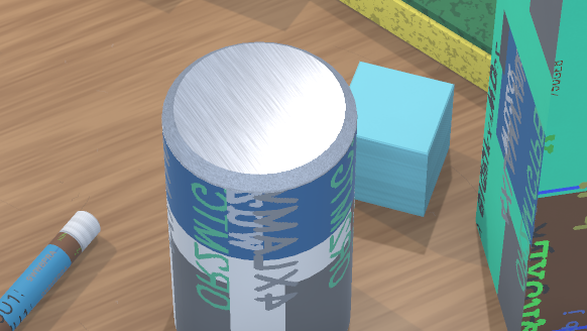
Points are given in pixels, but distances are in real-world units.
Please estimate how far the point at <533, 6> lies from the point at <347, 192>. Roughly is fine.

Straight line: 4 in.

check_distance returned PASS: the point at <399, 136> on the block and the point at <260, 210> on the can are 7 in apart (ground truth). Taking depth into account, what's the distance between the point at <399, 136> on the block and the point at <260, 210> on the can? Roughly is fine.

That's given as 7 in.

